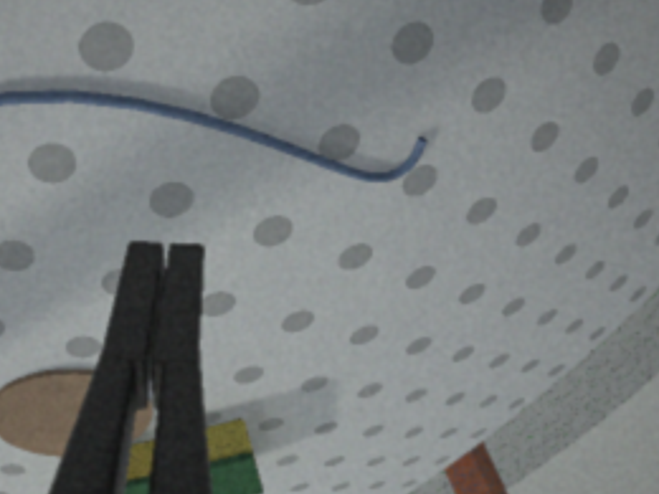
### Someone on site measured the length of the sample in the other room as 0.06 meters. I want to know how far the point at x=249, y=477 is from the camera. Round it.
0.37 meters.

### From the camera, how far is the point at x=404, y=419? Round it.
0.46 meters.

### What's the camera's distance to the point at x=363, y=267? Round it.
0.3 meters.

